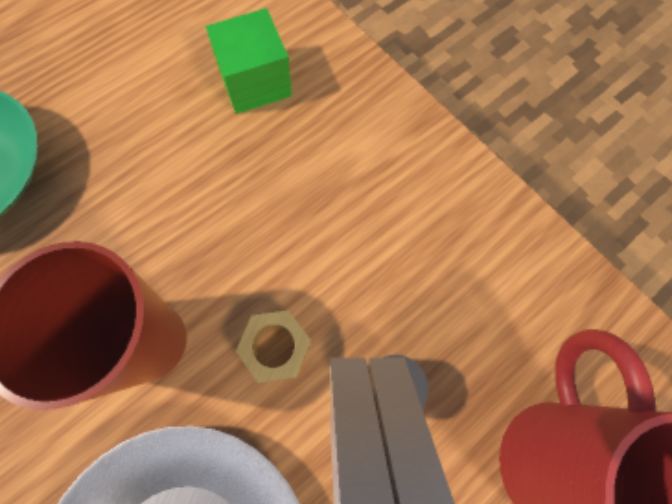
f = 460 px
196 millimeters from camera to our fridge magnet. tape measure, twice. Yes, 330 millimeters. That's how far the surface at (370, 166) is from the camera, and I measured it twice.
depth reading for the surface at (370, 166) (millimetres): 330
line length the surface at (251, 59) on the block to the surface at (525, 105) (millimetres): 1005
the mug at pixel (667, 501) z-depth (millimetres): 246
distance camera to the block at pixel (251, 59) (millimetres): 297
